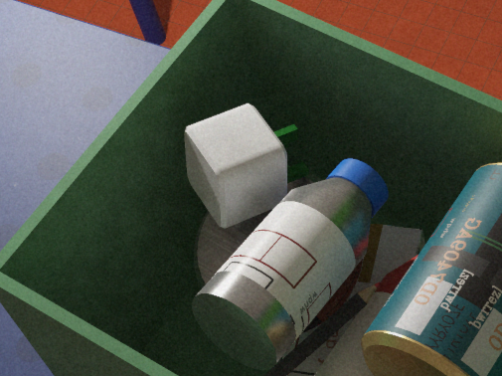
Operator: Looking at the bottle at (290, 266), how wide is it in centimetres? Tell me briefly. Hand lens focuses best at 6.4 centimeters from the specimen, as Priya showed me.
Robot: Around 4.7 centimeters, I'd say.
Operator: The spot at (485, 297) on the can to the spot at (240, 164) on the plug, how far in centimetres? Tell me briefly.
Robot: Close to 14.5 centimeters.
